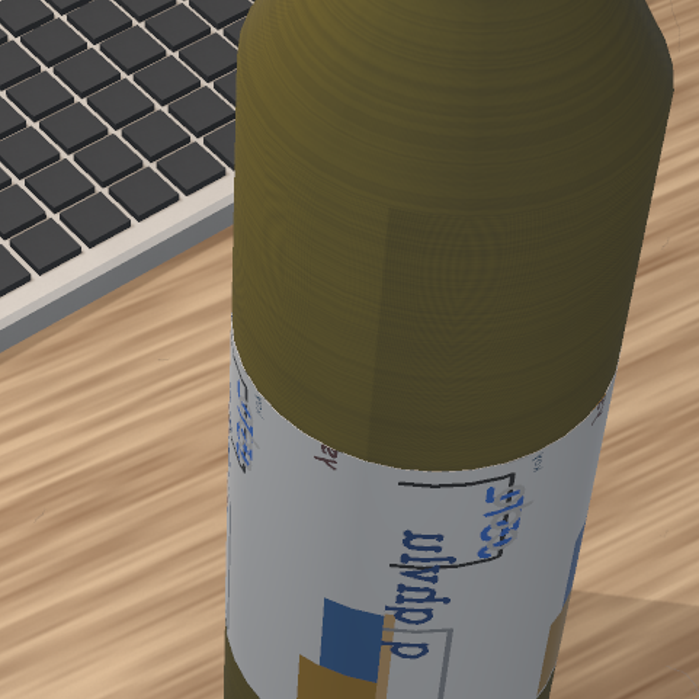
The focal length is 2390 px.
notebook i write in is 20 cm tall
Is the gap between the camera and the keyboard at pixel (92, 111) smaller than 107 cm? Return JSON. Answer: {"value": true}
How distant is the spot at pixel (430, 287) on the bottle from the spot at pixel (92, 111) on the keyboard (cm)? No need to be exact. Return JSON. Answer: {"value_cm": 34}
